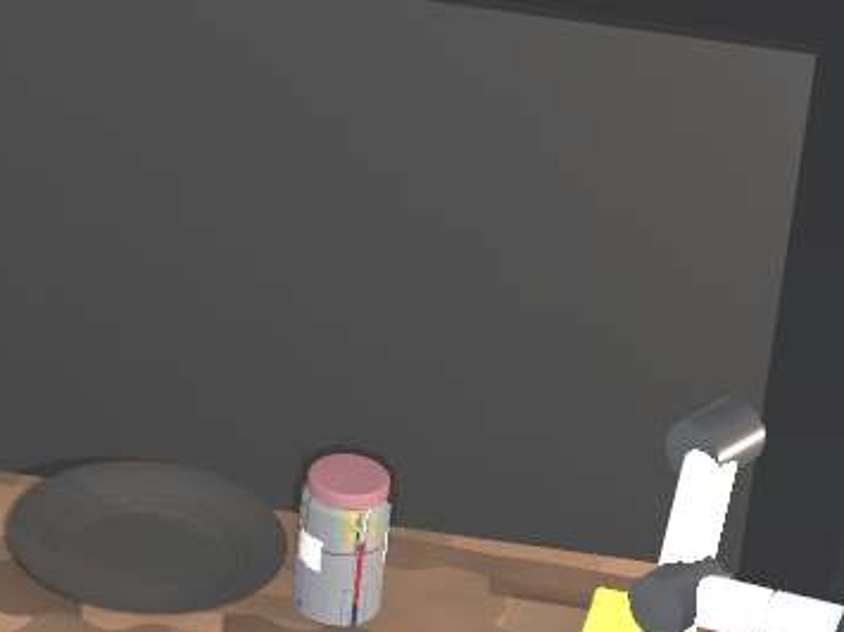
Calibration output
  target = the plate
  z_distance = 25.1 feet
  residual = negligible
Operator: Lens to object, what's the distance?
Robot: 25.1 feet
